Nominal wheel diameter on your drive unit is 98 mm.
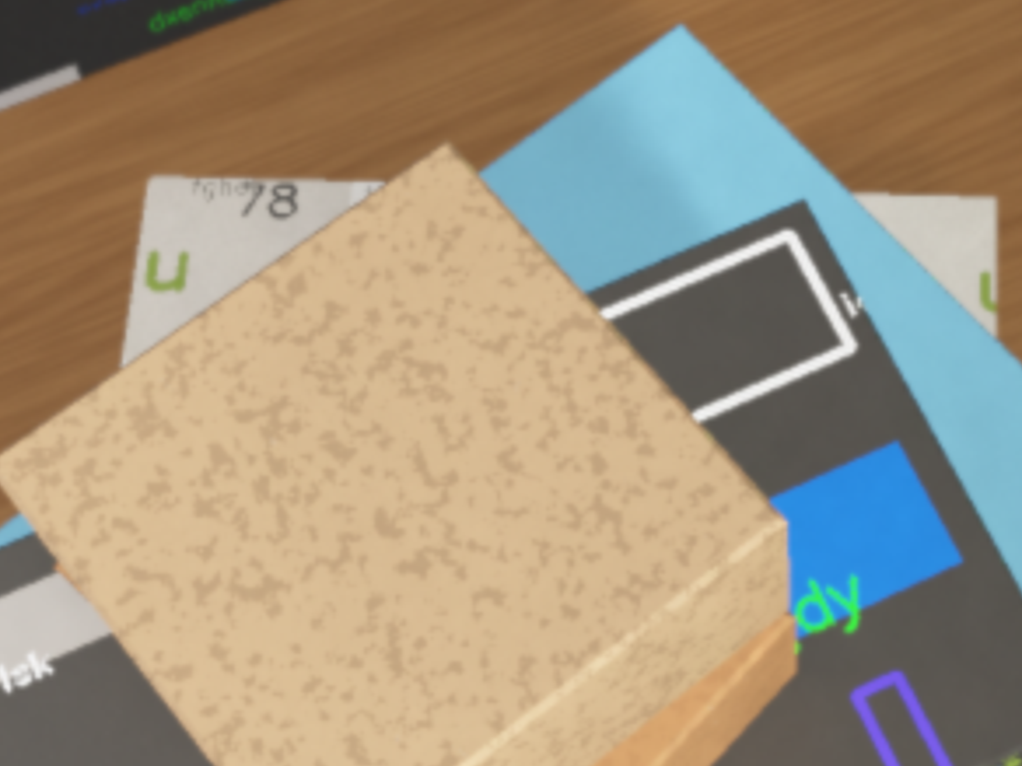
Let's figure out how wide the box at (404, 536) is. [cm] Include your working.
Distance ≈ 23.4 cm
Edges: (172, 706), (635, 350)
Span in pixels = √((635 − 172)² + (706 − 350)²) = 584 px
Focal length ≈ 2180 px
Actual span = distance × span in pixels ÷ focal length = 23.4 × 584 ÷ 2180 = 6.3 cm
